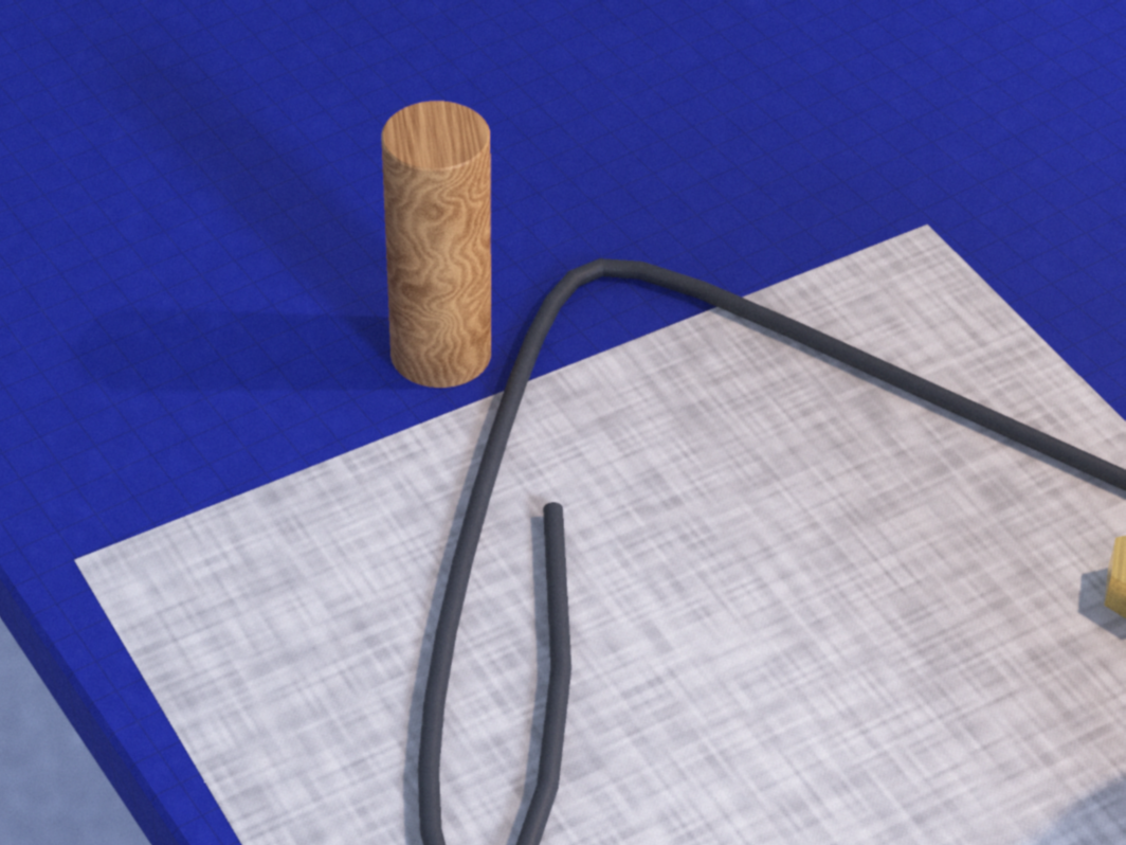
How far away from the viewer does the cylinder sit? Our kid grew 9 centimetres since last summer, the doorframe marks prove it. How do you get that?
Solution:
Physical size ≈ 3.1 cm
Edge pixels: (387, 244), (490, 243)
Size in the image = sqrt((490 - 387)^2 + (244 - 243)^2) = 103 px
Focal length ≈ 2690 px
Depth = focal length * physical size / size in the image = 2690 * 3.1 / 103 = 81.0 cm
